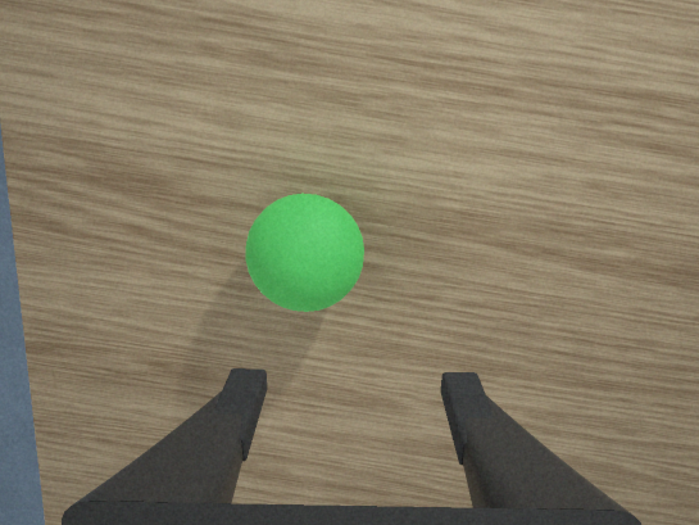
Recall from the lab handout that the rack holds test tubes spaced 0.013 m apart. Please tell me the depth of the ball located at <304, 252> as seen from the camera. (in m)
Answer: 0.24
